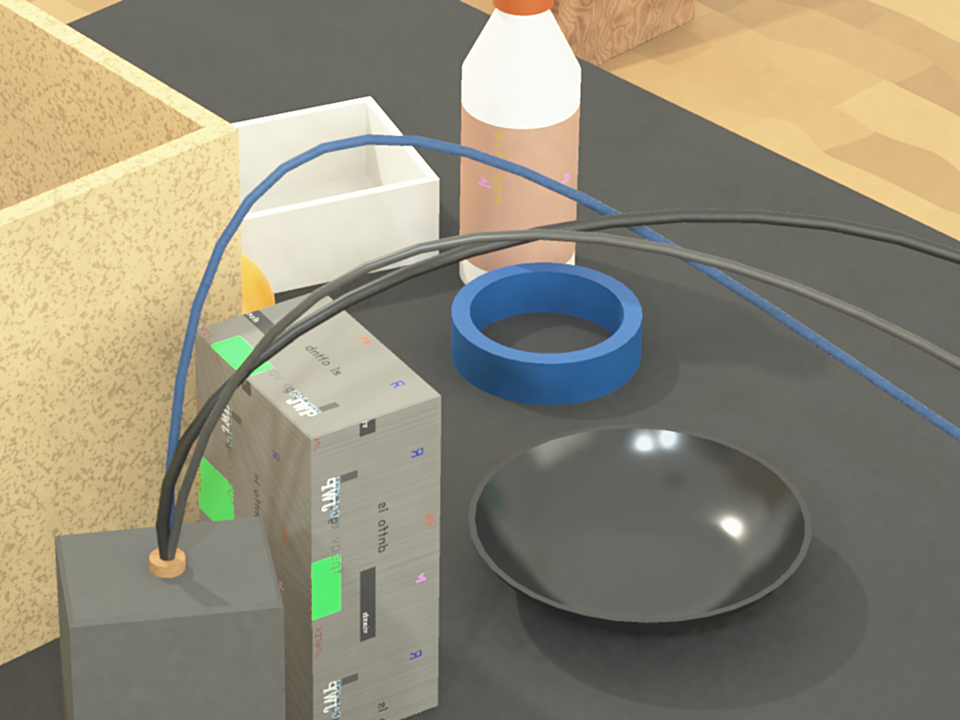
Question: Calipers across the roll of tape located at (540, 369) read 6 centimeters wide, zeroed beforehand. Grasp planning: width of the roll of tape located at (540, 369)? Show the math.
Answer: Physical size ≈ 6.0 cm (as stated)
No estimate is needed, so the answer is 6.0 cm.
